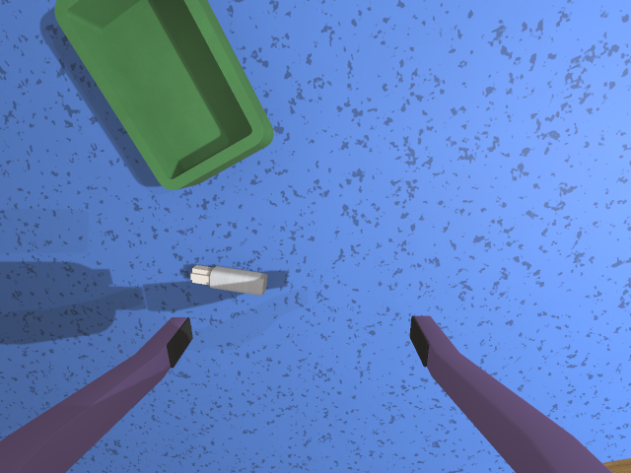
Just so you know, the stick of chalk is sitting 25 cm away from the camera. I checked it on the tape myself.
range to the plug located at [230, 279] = 21 cm.
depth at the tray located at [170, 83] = 18.6 cm.
